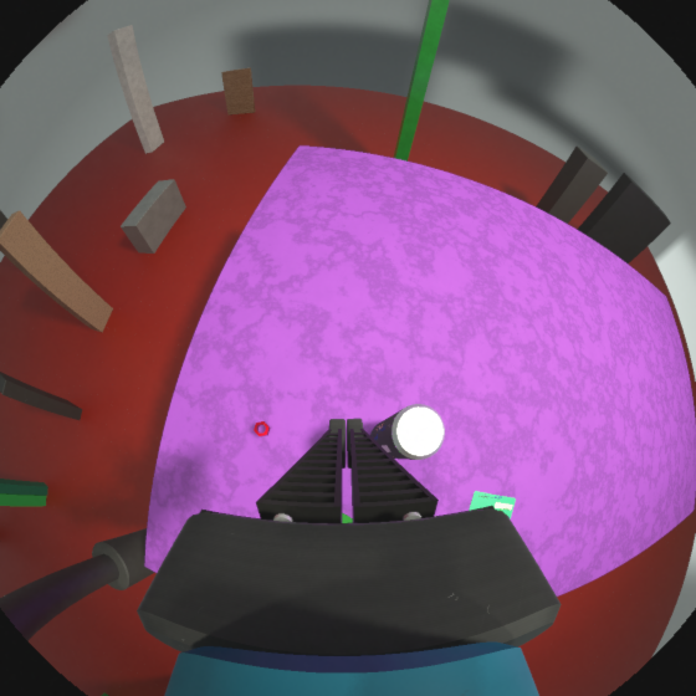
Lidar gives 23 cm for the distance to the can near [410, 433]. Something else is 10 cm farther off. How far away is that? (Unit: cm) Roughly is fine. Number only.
33

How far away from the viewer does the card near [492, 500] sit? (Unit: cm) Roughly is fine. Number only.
32

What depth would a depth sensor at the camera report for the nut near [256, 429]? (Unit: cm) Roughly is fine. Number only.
33

